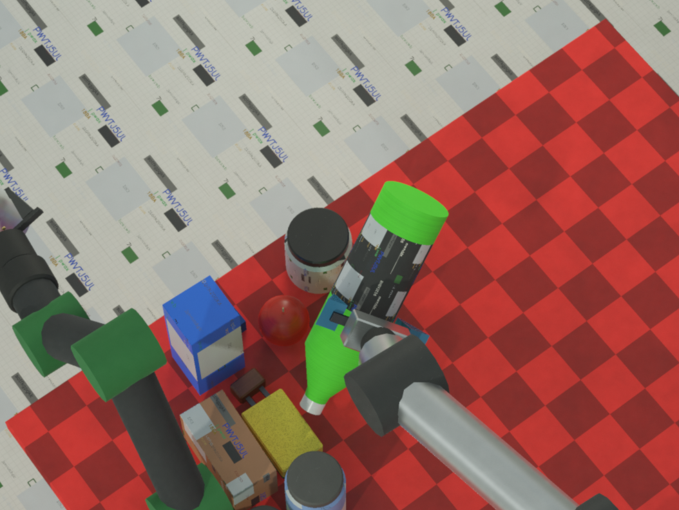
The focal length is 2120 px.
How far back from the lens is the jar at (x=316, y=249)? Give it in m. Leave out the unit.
2.74
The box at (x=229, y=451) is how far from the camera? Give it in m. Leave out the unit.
2.63
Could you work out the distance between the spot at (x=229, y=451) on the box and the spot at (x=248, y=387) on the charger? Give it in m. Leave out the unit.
0.12
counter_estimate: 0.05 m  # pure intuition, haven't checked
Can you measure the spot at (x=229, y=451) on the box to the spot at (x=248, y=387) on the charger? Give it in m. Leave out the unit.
0.12
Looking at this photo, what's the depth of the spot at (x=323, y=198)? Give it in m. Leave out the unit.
3.57
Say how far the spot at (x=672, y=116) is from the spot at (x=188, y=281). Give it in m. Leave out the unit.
0.95
